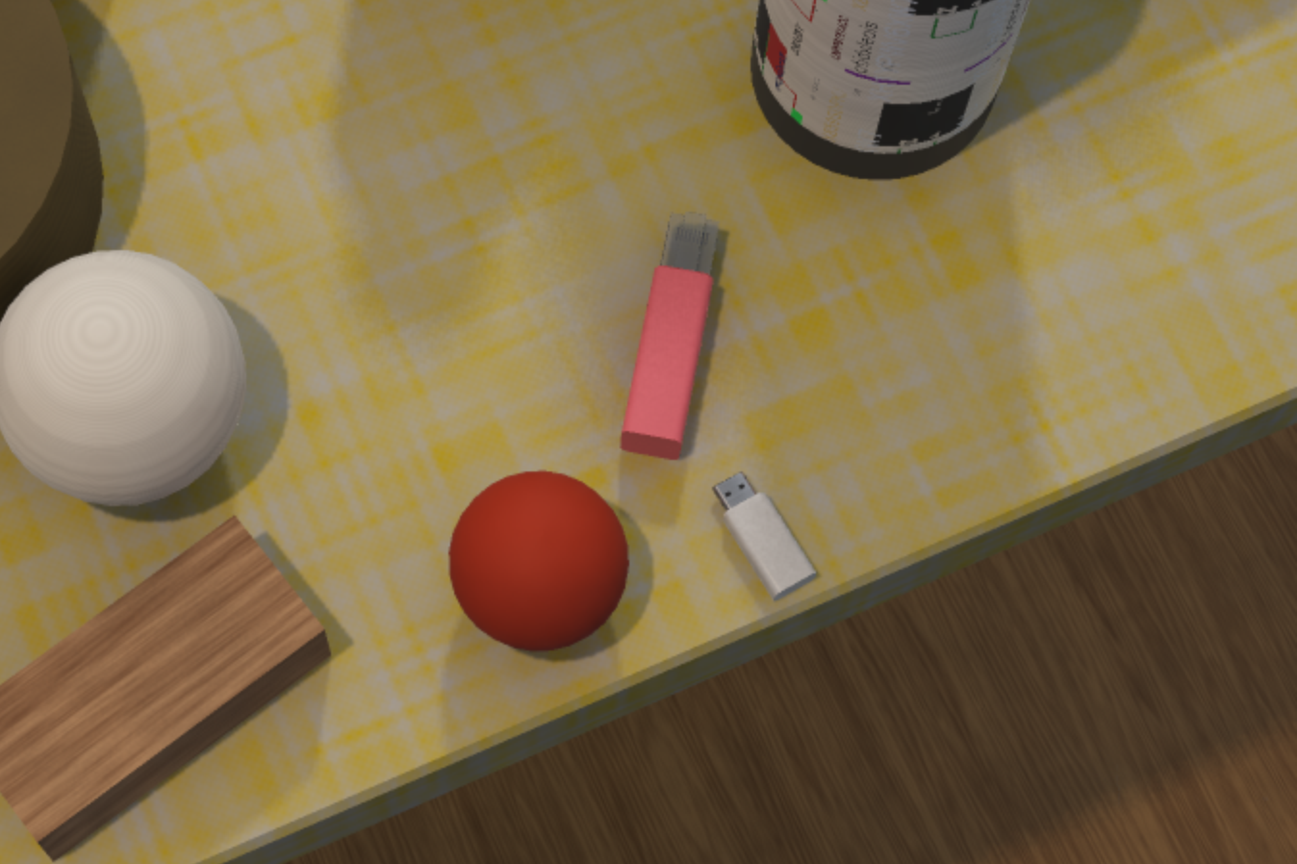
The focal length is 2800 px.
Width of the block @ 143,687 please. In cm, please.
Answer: about 3.8 cm
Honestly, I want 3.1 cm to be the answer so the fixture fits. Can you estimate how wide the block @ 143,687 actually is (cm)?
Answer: about 3.8 cm
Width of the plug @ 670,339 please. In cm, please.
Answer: about 1.3 cm
